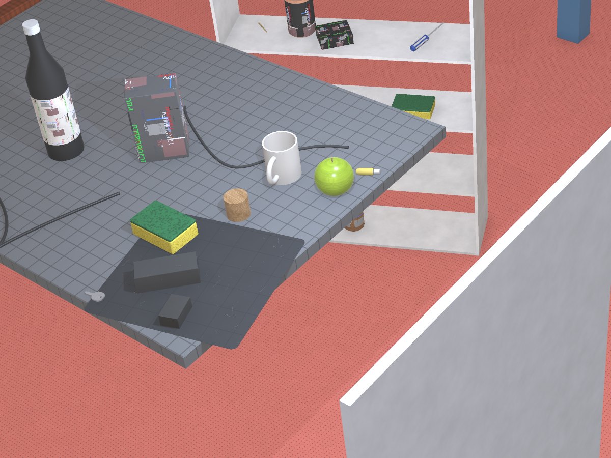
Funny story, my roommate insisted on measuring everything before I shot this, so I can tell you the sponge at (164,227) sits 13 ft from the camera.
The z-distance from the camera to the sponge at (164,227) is 13 ft.
